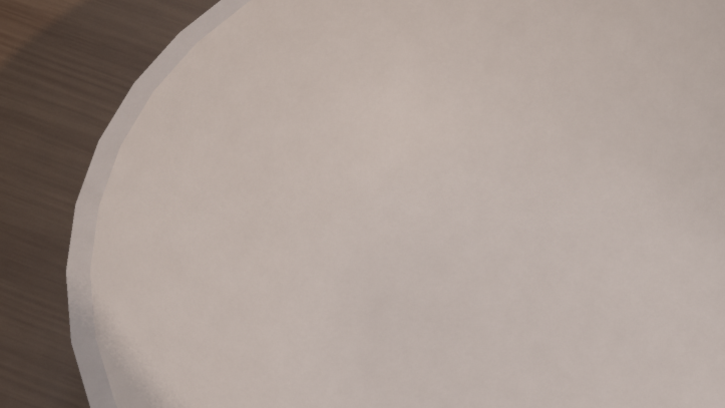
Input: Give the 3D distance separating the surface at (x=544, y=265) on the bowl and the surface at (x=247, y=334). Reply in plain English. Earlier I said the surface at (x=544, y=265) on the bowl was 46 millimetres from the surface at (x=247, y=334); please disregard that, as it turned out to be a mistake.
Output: The direct distance between the surface at (x=544, y=265) on the bowl and the surface at (x=247, y=334) works out to 44 millimetres.
